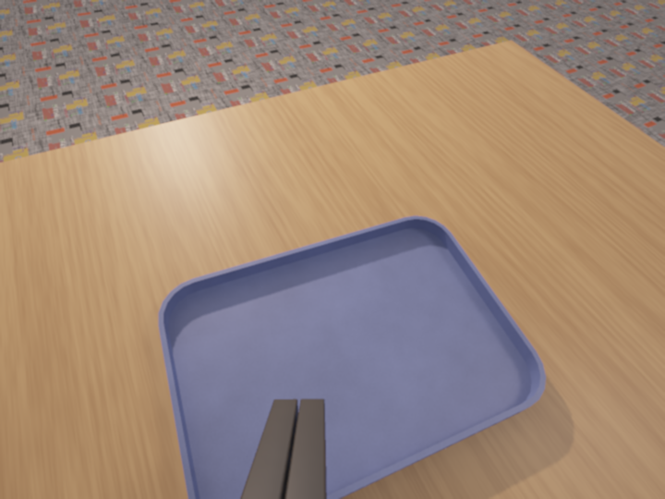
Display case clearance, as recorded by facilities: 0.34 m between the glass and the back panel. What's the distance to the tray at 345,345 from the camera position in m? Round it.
0.25 m

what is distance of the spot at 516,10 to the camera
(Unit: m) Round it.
2.26 m

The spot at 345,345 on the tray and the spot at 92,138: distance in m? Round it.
1.54 m

